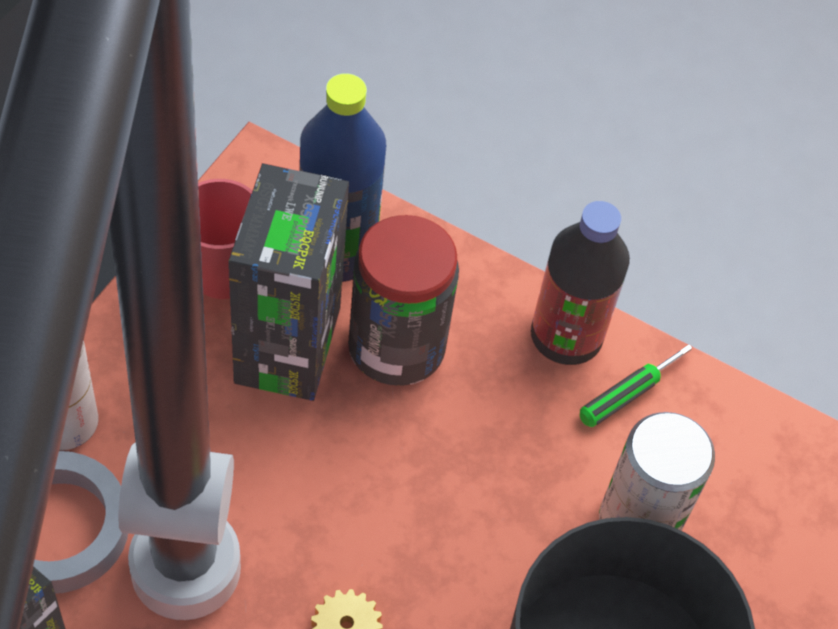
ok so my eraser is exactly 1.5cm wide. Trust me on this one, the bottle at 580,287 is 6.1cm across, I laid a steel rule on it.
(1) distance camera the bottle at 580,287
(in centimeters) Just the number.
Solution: 120.1
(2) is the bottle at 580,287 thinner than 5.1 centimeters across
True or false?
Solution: False
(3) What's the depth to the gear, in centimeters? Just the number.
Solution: 114.3
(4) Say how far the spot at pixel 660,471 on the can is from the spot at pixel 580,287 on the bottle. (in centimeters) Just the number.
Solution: 17
